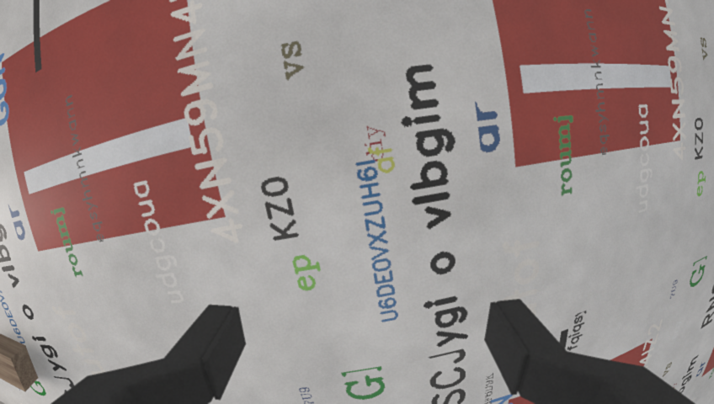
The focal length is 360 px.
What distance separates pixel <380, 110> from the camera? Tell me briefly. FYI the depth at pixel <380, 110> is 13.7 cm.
It's 13.7 cm, as stated.
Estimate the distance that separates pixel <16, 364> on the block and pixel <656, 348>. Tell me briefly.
46.1 cm
